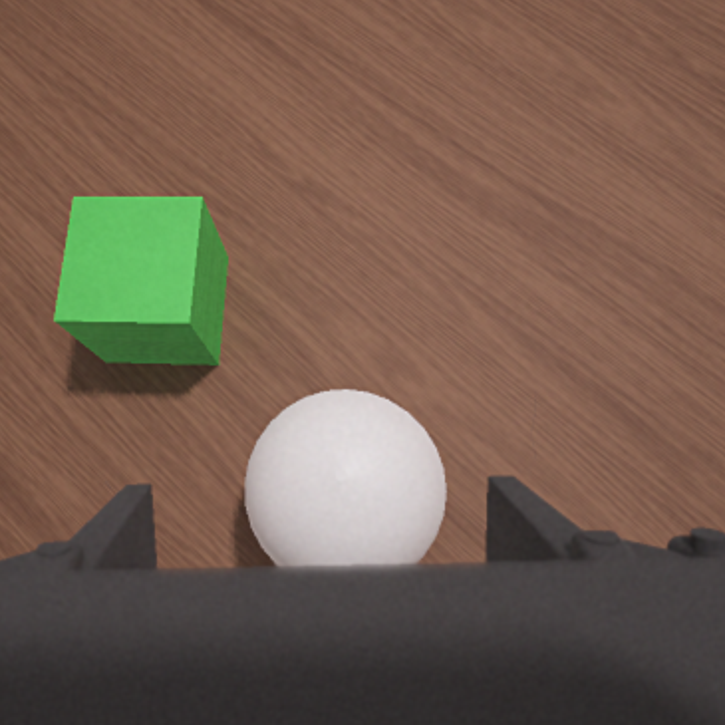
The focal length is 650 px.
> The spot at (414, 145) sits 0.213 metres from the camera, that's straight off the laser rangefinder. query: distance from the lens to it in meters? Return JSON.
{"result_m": 0.213}
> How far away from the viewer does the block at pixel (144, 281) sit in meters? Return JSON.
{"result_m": 0.161}
